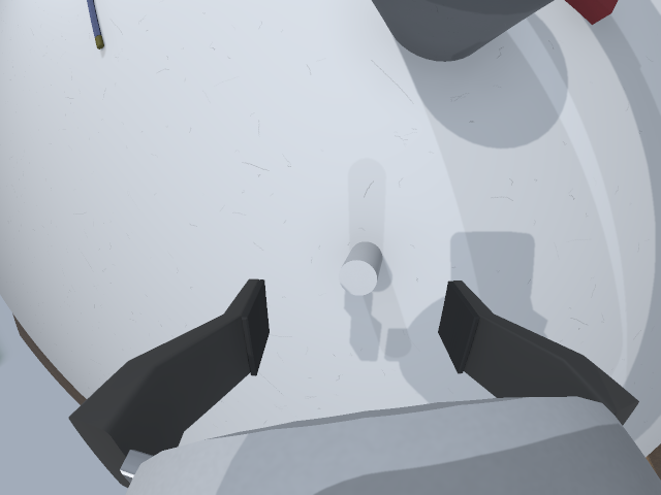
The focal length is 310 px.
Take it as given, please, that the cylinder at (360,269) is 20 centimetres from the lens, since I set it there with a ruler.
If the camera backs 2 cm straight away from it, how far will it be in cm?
22
